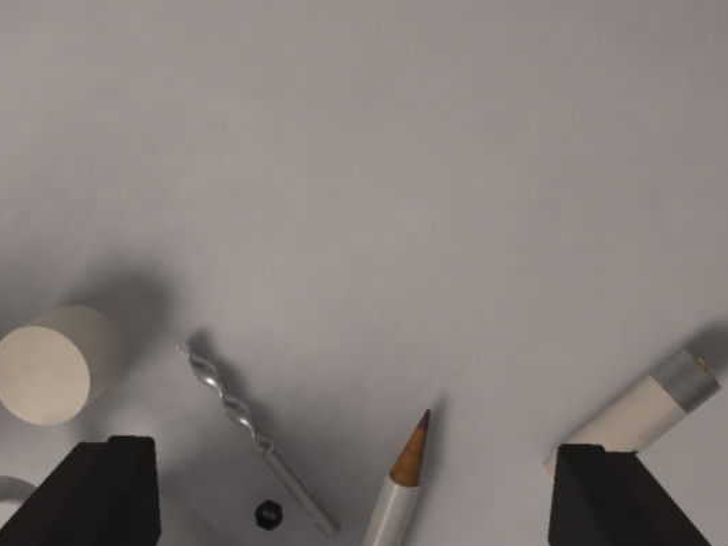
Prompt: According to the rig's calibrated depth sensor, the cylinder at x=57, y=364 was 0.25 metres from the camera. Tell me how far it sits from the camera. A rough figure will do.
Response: 0.25 metres

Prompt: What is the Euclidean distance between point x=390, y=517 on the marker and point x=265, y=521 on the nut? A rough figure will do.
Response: roughly 0.05 metres

